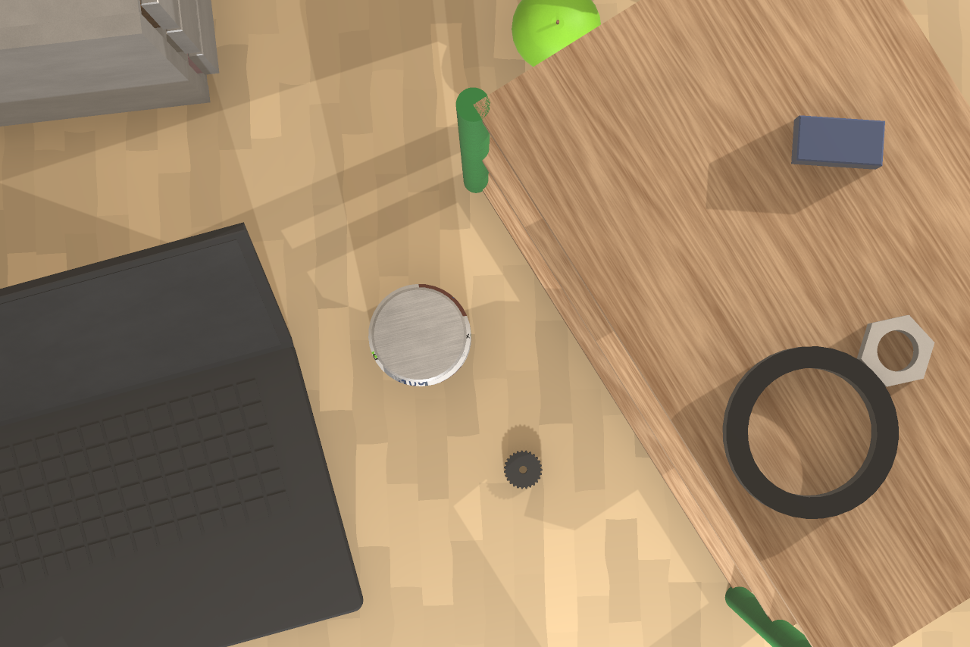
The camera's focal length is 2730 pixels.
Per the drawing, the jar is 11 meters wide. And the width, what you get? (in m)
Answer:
About 0.08 meters, going by the photo. Is 11 meters a typo?
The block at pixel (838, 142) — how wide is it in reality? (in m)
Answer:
~0.03 meters
